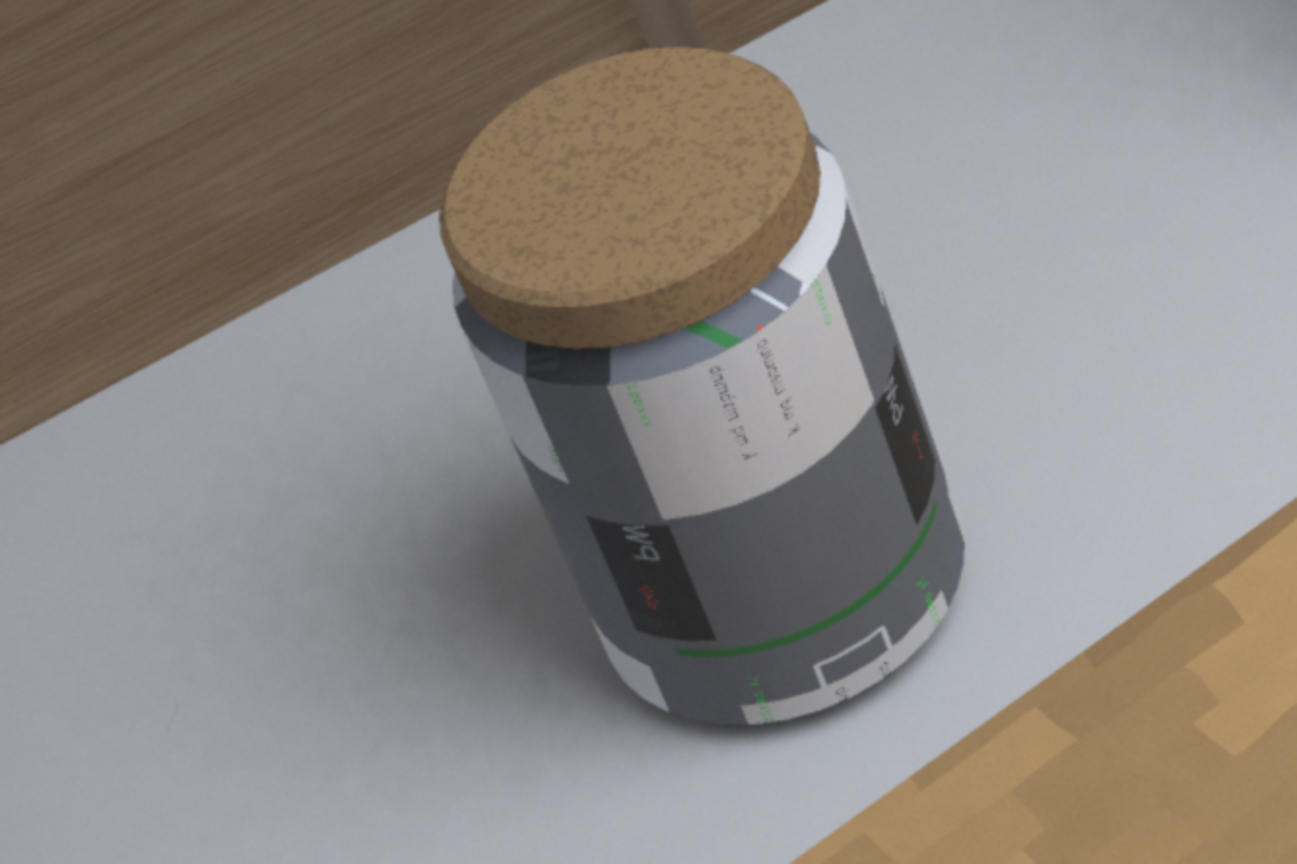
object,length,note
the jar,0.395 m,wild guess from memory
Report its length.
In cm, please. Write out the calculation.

Depth ≈ 77.8 cm
Edge pixels: (571, 70), (849, 696)
Apparent size = √((849 - 571)² + (696 - 70)²) = 685 px
Focal length ≈ 3780 px
Actual size = depth × apparent size / focal length = 77.8 × 685 / 3780 = 14.1 cm
